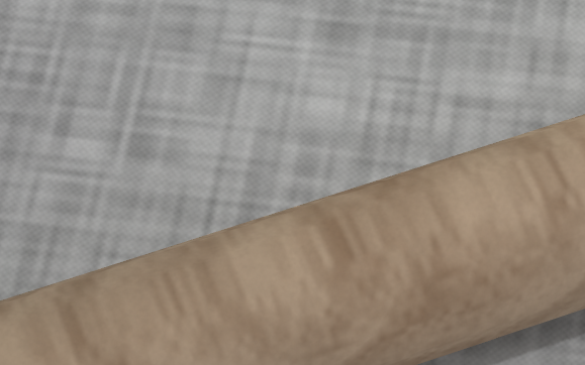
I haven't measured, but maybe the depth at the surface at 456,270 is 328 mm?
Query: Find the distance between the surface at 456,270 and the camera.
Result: Looks like 388 mm.
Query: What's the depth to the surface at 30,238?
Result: Roughly 420 mm from the viewpoint.
